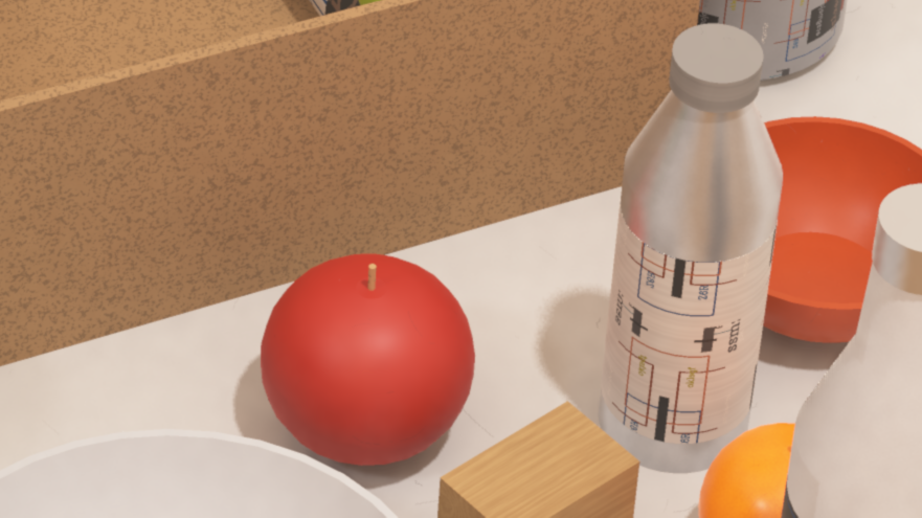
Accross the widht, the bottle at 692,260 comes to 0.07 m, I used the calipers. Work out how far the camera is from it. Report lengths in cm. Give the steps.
True span = 7.0 cm, as given
Edges: (616, 239), (771, 256)
Span in the image = √((771 − 616)² + (256 − 239)²) = 156 px
Focal length ≈ 4110 px
Distance = focal length × true span / span in the image = 4110 × 7.0 / 156 = 184.4 cm
